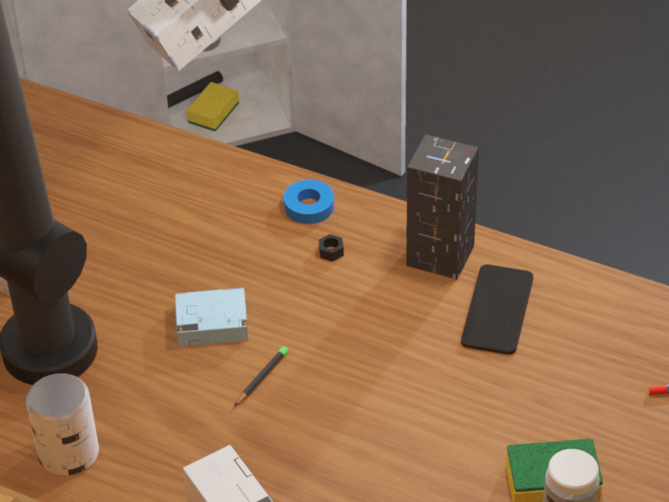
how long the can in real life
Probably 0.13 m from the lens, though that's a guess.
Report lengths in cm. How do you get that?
Distance from the camera: about 215.7 cm
Opposite edges: (52, 374), (72, 474)
Apparent size = sqrt((72 - 52)^2 + (474 - 374)^2) = 102 px
Focal length: about 1810 px
True size = distance from the camera * apparent size / focal length = 215.7 * 102 / 1810 = 12.2 cm
